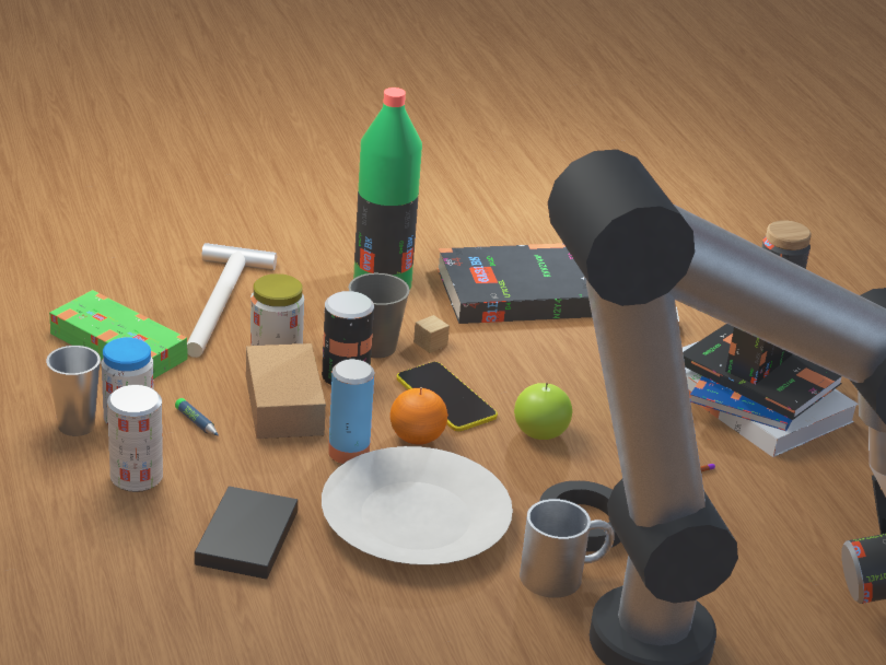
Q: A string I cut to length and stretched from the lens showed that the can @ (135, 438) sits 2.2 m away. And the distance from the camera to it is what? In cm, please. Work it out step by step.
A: Distance ≈ 220.0 cm, as given
So the depth is 220.0 cm.
